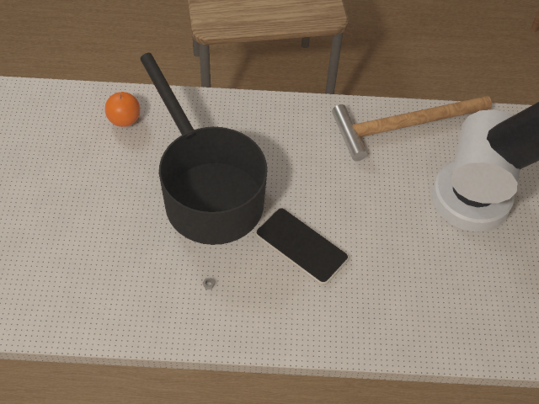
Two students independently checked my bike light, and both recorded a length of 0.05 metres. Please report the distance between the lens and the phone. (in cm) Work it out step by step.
Actual size ~ 14.5 cm
Edge pixels: (267, 219), (337, 271)
Size in the image = sqrt((337 - 267)**2 + (271 - 219)**2) = 87 px
Focal length ~ 800 px
Distance from the camera = focal length * actual size / size in the image = 800 * 14.5 / 87 = 133.3 cm
